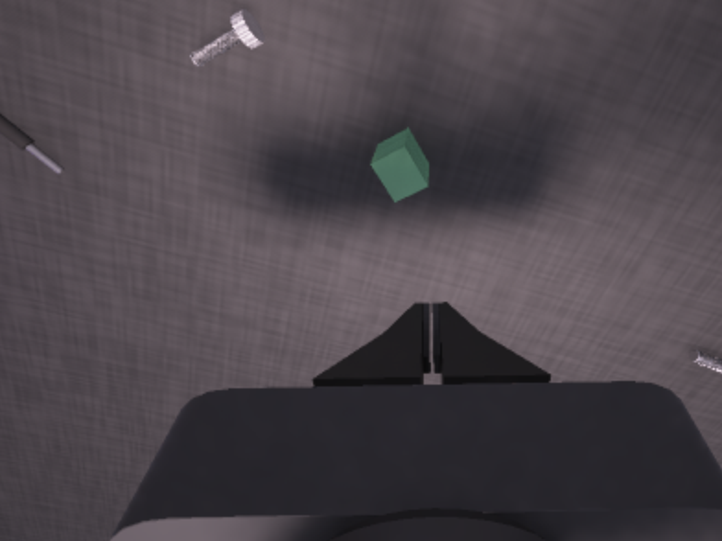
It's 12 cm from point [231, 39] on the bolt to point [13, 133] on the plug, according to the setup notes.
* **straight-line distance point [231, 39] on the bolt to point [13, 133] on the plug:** 12 cm.
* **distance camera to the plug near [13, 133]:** 23.8 cm.
